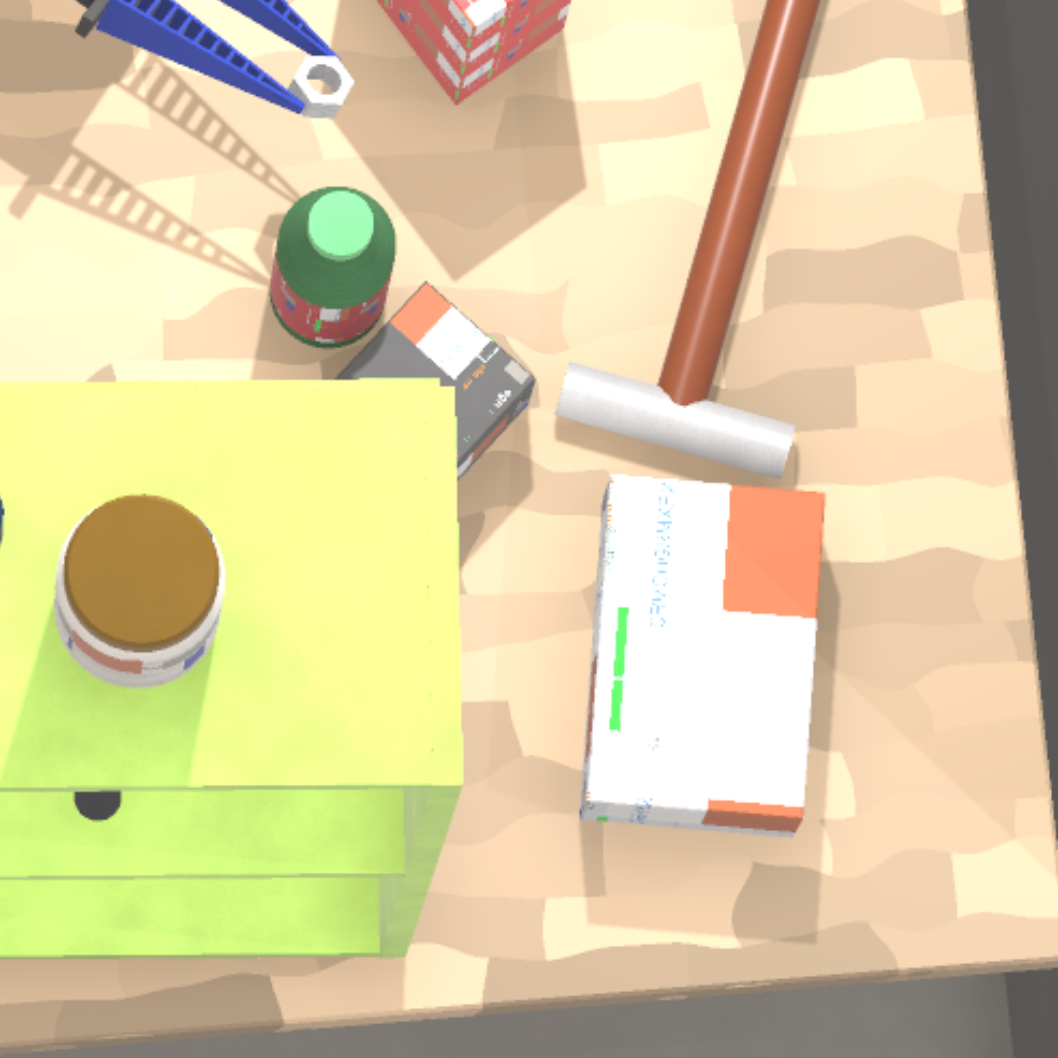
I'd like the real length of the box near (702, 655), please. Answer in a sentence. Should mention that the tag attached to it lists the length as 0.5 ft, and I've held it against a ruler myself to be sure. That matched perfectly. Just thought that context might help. The span of the box near (702, 655) along its longest direction is 0.5 ft.
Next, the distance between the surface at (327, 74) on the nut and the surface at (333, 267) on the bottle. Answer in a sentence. Taking depth into account, the surface at (327, 74) on the nut and the surface at (333, 267) on the bottle are 0.3 ft apart.
